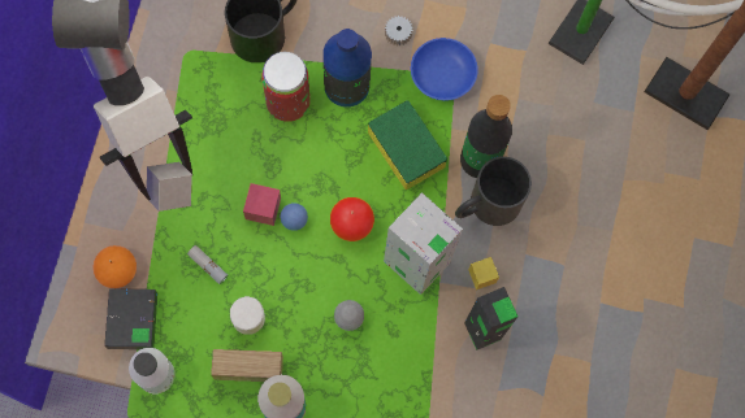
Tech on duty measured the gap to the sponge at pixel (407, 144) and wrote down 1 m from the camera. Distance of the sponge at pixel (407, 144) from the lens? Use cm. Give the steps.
Distance from the camera = 100.0 cm (given)
There's nothing to calculate: the depth is 100.0 cm.
